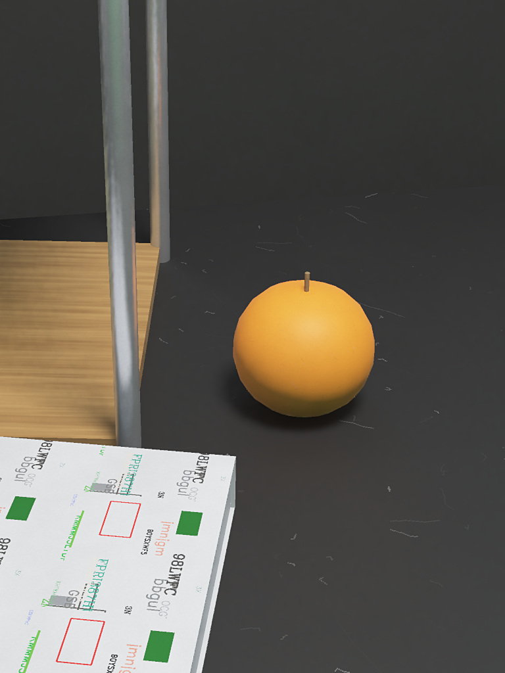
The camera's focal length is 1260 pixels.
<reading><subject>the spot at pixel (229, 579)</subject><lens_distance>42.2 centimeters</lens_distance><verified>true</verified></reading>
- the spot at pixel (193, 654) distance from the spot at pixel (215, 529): 5.6 centimeters
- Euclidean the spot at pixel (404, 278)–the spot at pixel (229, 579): 23.3 centimeters
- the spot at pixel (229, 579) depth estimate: 42.2 centimeters
